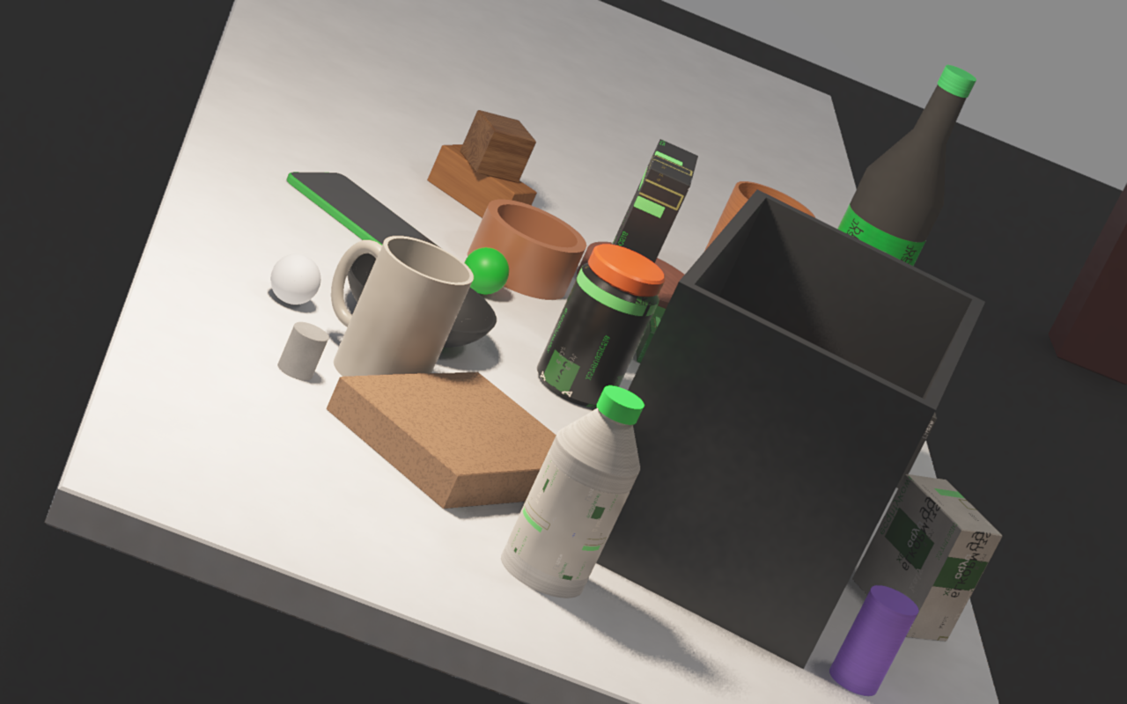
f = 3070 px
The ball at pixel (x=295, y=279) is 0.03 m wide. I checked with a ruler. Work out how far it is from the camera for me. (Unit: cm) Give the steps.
Real size = 3.0 cm (from the question)
Edge pixels: (277, 297), (313, 261)
Size in pixels = sqrt((313 - 277)^2 + (297 - 261)^2) = 51 px
Distance from the camera = focal length * real size / size in pixels = 3070 * 3.0 / 51 = 180.6 cm
